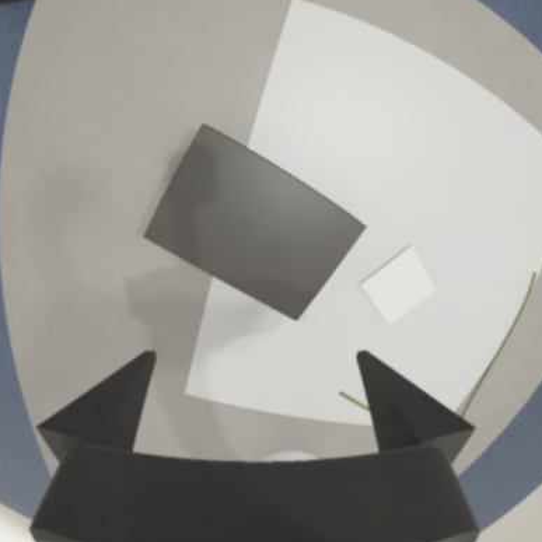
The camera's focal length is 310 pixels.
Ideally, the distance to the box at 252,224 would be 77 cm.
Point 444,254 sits 24.7 cm from the camera.
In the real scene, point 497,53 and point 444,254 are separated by 19.5 cm, point to point.
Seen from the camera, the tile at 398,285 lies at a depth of 25.2 cm.
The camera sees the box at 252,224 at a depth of 19.9 cm.
